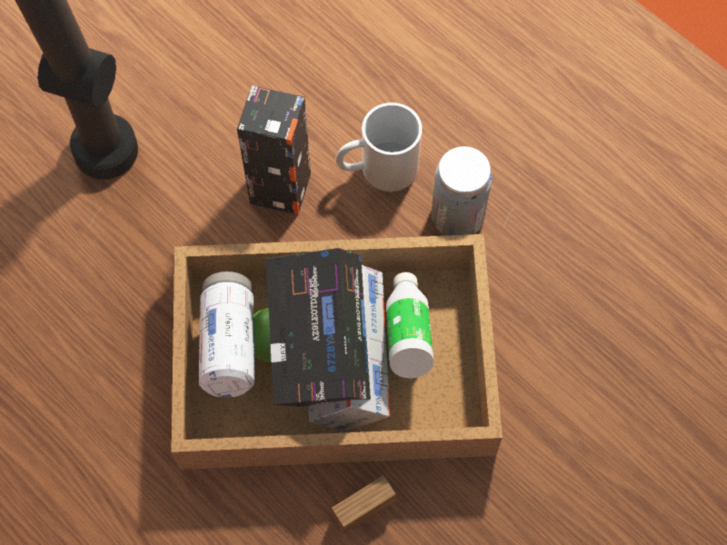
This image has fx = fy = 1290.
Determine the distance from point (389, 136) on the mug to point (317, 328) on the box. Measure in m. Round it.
0.4 m.
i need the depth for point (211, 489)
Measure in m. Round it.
1.5 m.
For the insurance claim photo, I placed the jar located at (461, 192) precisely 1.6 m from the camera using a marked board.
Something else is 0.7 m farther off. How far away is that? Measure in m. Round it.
2.3 m.
